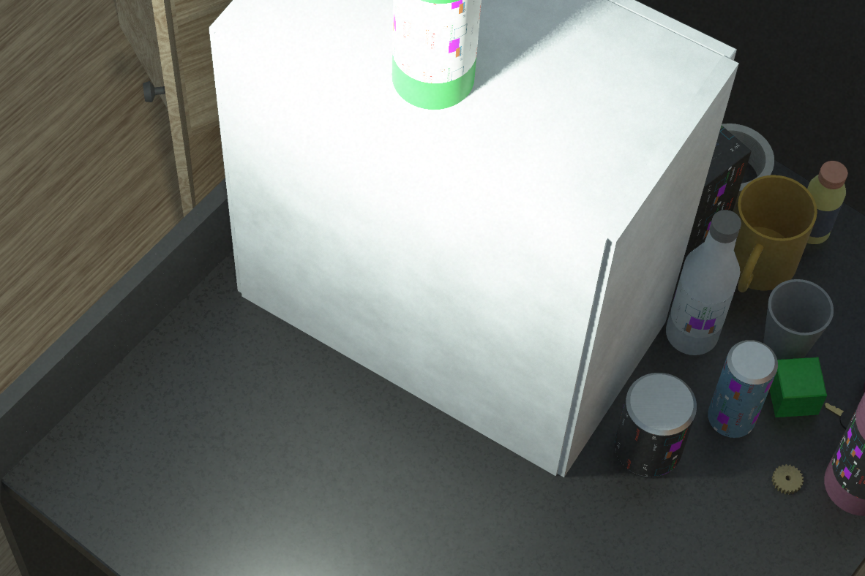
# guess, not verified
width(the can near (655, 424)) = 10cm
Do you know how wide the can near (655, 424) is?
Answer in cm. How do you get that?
Depth ≈ 196.4 cm
Opposite edges: (622, 413), (688, 435)
Apparent span = √((688 - 622)² + (435 - 413)²) = 70 px
Focal length ≈ 1880 px
Real span = depth × apparent span / focal length = 196.4 × 70 / 1880 = 7.3 cm
